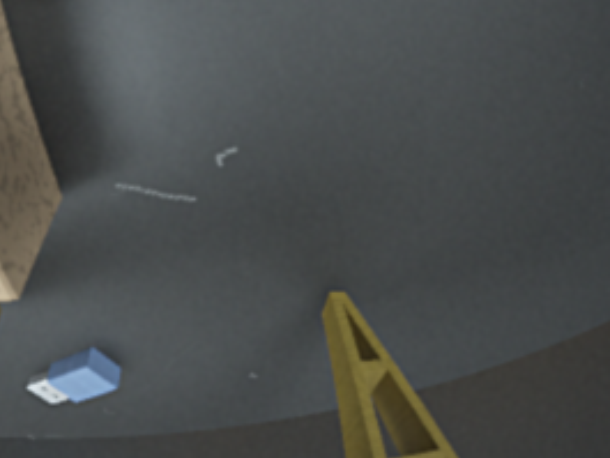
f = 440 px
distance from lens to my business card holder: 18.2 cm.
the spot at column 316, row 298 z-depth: 12 cm
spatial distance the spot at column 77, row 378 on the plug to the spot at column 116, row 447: 46.4 cm
